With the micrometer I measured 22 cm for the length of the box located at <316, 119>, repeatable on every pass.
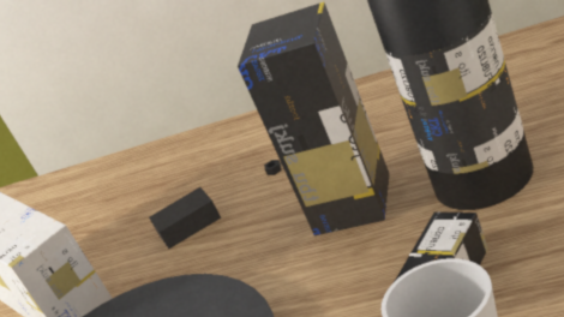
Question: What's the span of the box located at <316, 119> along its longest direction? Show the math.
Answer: True size = 22.0 cm (from the question)
No estimate is needed, so the answer is 22.0 cm.
